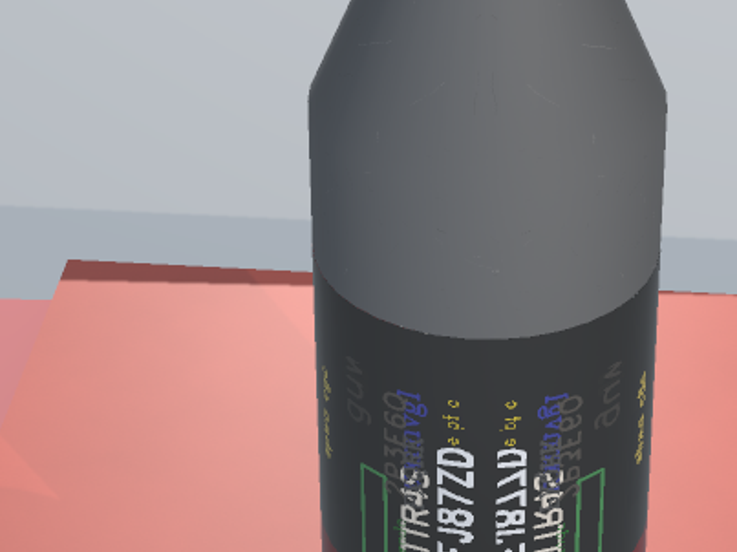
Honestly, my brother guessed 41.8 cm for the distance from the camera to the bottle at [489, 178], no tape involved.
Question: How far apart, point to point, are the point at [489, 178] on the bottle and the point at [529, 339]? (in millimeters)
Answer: 40

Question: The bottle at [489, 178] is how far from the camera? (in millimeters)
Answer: 522

